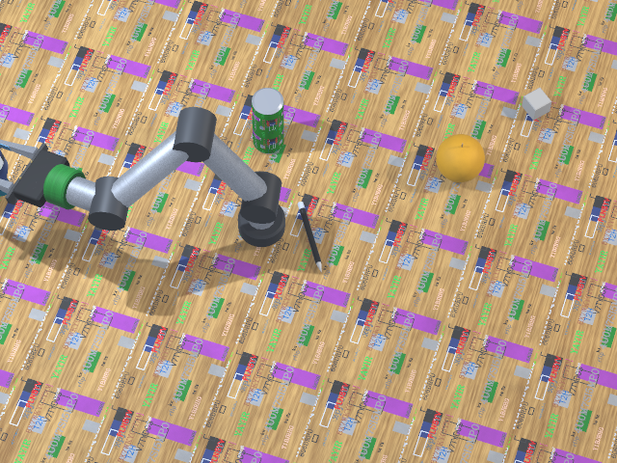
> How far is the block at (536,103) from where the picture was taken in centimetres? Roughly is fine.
355
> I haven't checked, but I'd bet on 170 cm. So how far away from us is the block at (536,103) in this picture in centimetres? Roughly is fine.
355
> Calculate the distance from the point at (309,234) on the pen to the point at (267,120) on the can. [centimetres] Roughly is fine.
20
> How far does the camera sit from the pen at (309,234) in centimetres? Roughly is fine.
345
